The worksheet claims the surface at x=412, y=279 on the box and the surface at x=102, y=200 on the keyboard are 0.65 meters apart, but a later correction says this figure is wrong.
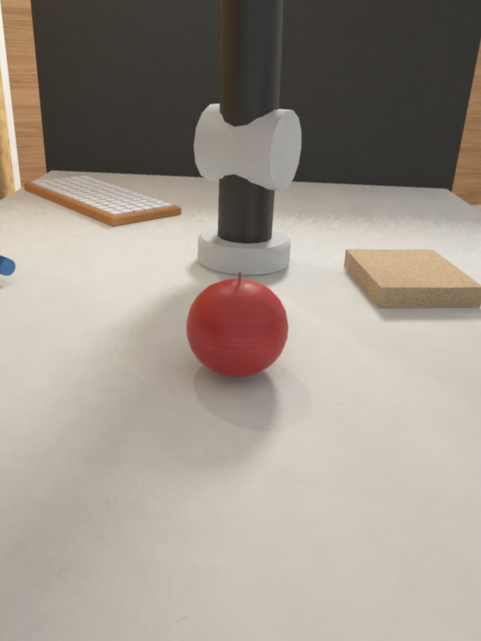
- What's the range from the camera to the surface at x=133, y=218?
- Estimated at 0.899 meters.
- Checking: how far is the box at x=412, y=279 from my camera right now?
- Its depth is about 0.653 meters.
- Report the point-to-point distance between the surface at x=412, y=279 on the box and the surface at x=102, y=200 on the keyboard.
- About 0.54 meters.
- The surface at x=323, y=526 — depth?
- I'd estimate 0.336 meters.
